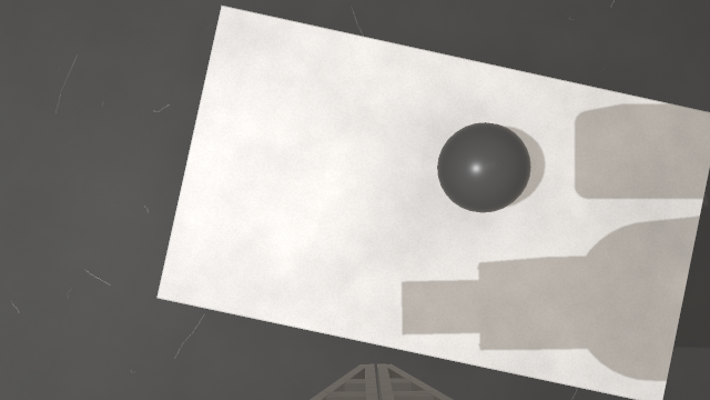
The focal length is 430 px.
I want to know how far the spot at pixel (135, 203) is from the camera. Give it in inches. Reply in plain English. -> The z-distance from the camera to the spot at pixel (135, 203) is 10.2 inches.
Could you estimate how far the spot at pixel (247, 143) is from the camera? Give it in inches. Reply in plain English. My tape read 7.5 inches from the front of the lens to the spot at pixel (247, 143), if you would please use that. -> The z-distance from the camera to the spot at pixel (247, 143) is 7.5 inches.
